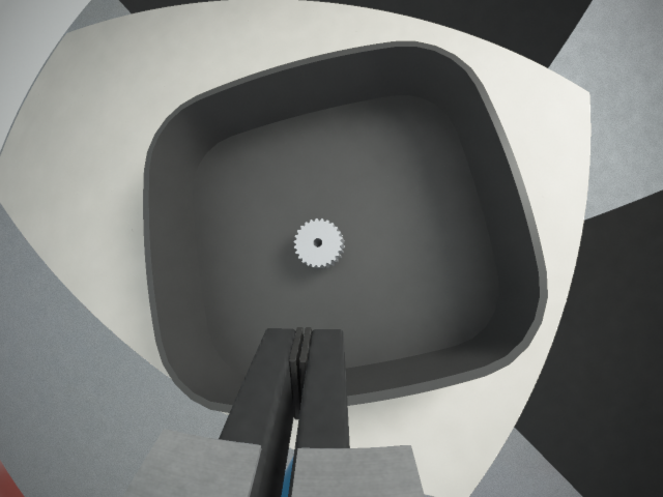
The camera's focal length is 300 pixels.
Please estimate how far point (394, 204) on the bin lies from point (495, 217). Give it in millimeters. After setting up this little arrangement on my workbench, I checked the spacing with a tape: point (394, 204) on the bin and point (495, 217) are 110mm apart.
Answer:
That's given as 110mm.
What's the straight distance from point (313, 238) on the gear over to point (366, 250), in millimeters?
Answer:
It comes to 59mm.
